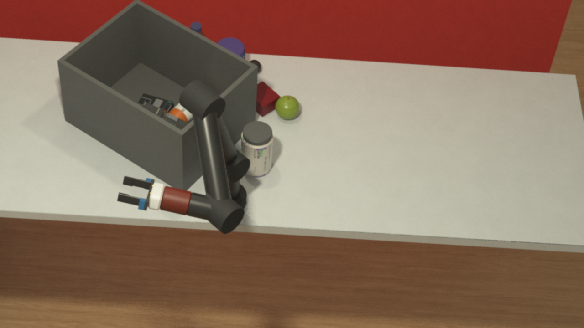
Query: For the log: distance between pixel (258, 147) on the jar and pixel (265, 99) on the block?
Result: 0.25 meters
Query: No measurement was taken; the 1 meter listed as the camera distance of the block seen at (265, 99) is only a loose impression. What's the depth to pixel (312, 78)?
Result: 3.21 meters
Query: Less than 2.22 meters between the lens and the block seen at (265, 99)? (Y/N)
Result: N
